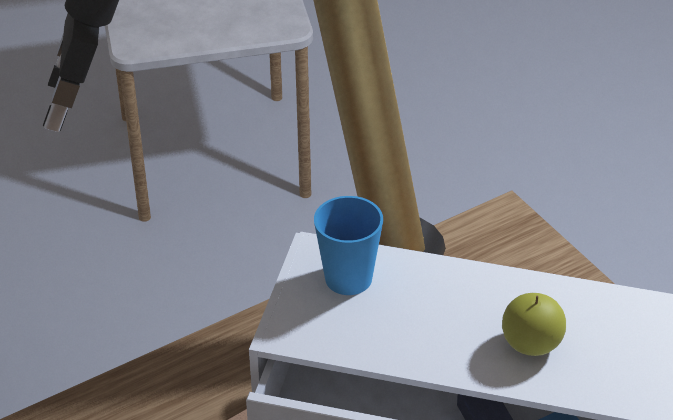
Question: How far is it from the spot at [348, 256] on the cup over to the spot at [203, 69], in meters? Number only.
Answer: 2.39

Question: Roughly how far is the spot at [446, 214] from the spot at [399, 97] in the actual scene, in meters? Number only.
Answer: 0.45

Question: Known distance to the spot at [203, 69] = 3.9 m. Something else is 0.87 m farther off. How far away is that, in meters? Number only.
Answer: 4.77

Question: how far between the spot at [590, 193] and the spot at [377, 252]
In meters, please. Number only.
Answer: 1.93

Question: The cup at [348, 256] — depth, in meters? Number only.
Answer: 1.58

